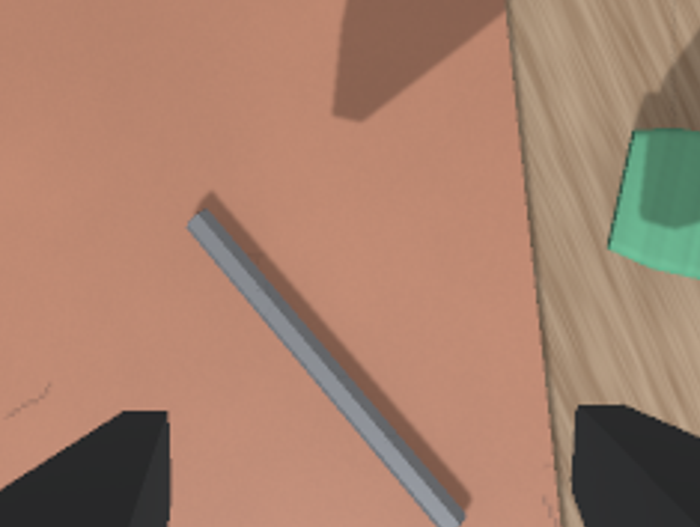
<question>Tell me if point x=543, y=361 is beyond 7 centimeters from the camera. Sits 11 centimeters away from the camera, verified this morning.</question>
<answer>Yep.</answer>
